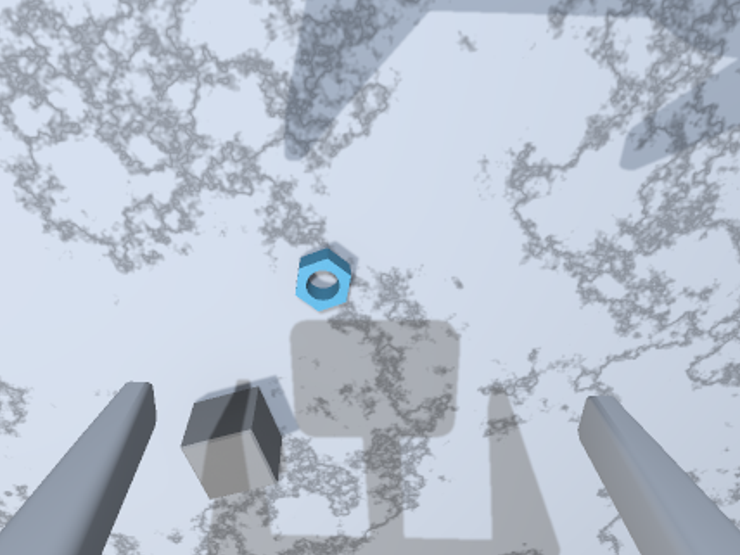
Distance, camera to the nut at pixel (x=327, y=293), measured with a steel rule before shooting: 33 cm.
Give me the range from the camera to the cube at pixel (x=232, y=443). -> 32.8 cm
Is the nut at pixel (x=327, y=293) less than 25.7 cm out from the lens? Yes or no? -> No
